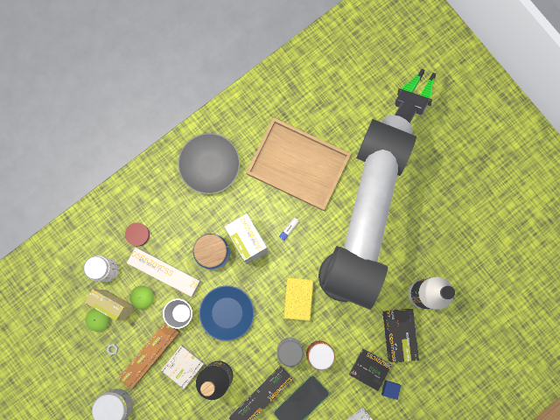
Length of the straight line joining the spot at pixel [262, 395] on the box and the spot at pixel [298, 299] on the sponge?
0.8 feet
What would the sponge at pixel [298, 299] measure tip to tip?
0.3 feet
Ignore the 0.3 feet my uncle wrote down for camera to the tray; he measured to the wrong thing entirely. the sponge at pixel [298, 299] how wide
0.2 feet
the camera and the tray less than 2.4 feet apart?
No
